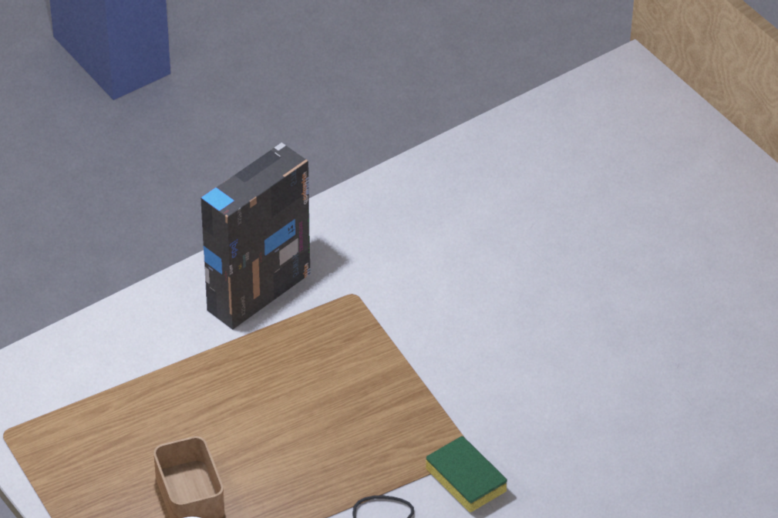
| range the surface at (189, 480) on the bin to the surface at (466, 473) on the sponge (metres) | 0.39 |
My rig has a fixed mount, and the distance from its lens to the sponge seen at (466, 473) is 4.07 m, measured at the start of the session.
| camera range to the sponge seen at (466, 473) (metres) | 4.07 |
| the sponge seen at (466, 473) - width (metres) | 0.07 |
